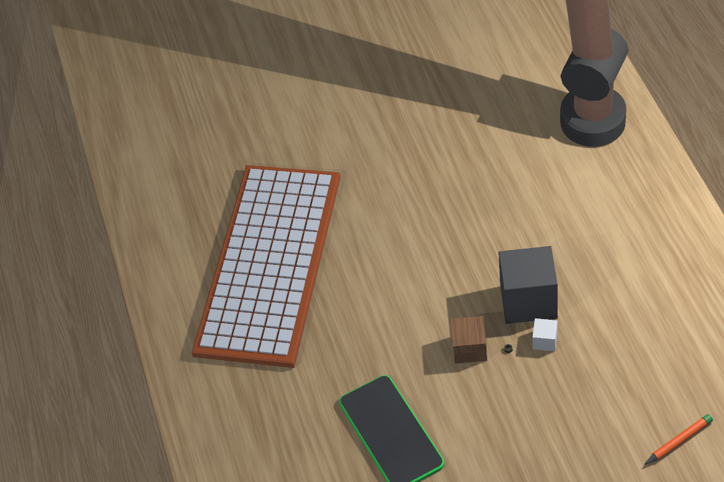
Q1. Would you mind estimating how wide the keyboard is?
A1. 0.13 m

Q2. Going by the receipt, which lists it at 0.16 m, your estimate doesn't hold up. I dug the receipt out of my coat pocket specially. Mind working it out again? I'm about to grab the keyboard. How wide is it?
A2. 0.16 m

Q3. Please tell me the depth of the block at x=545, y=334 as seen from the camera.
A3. 2.19 m

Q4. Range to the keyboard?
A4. 2.33 m

